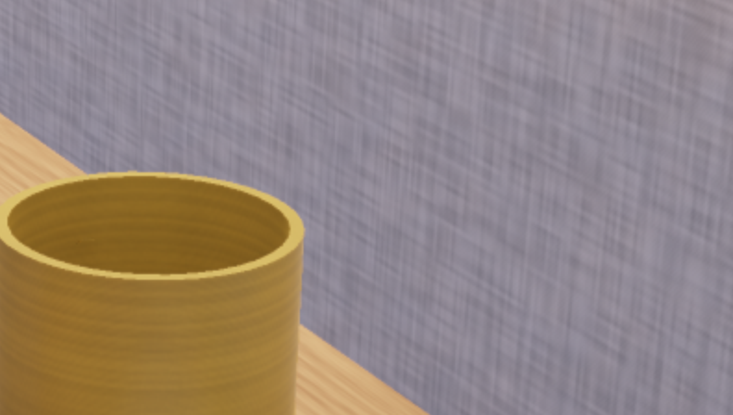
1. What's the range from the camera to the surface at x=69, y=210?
about 61 cm
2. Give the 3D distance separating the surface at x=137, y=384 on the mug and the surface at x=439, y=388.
about 60 cm
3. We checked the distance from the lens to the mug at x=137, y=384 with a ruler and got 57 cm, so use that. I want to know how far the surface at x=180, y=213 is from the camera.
about 63 cm
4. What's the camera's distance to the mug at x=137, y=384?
57 cm
